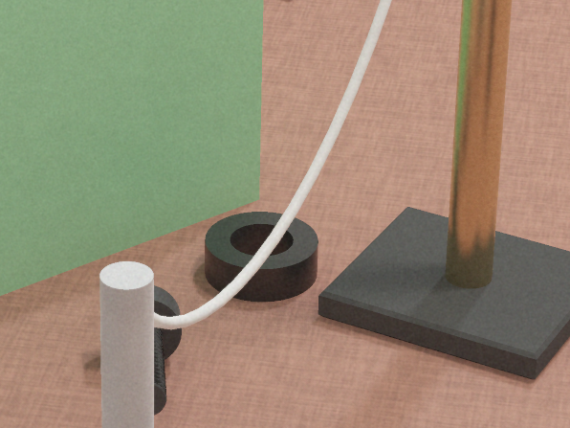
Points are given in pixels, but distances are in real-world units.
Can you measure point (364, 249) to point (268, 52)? 25.4 cm
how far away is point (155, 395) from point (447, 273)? 18.1 cm
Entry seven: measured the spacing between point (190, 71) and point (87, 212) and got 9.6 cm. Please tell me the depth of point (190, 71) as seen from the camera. 140.6 cm
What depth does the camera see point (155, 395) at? 126.3 cm
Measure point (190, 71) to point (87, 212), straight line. 9.6 cm
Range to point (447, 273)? 137.6 cm
